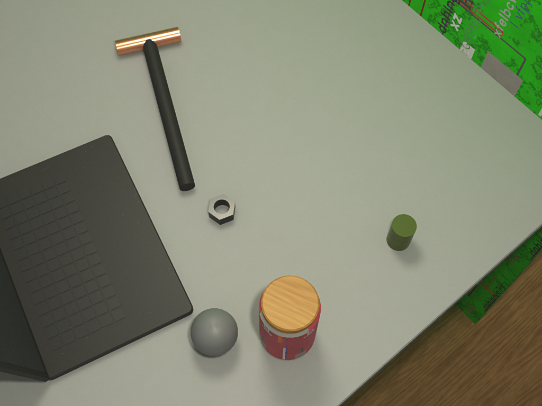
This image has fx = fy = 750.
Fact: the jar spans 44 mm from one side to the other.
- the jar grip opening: 44 mm
